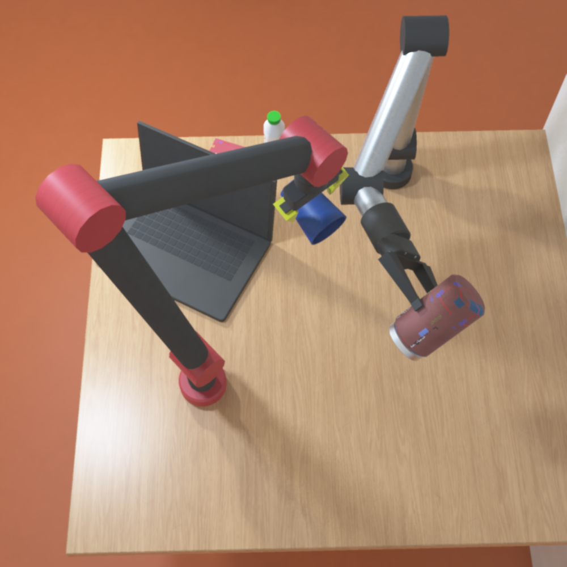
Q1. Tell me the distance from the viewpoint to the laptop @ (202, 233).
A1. 6.3 feet

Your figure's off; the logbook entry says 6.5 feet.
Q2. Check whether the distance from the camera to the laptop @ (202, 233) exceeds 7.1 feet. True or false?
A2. False

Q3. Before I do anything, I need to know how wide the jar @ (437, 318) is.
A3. 0.3 feet

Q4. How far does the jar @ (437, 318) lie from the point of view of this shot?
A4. 4.8 feet

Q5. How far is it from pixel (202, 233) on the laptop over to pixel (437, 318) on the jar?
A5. 2.3 feet

